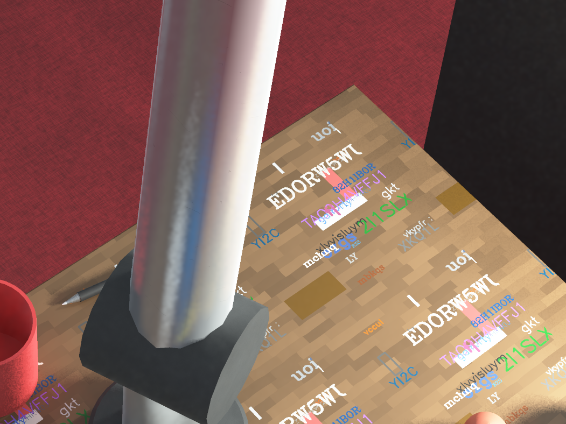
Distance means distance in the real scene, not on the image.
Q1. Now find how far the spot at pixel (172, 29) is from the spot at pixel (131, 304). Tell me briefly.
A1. The distance is about 0.29 m.

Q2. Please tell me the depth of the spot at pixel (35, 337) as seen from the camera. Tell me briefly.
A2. It's about 1.72 m away.

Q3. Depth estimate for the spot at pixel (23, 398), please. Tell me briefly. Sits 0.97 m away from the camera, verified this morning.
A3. The depth is 0.97 m.

